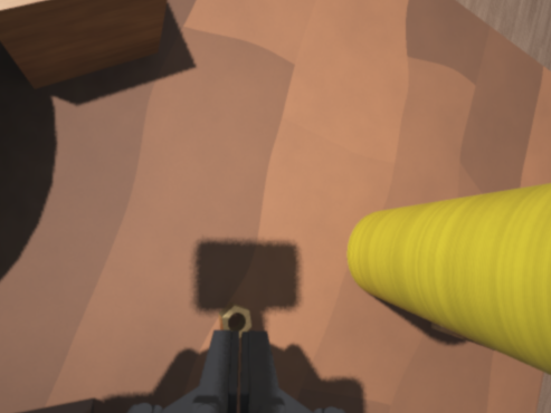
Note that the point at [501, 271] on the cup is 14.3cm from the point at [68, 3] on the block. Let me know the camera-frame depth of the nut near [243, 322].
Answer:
15.3cm
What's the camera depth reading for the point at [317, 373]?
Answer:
17.2cm
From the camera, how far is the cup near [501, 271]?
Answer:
10.3cm
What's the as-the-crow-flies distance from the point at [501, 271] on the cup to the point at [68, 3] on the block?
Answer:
14.3cm
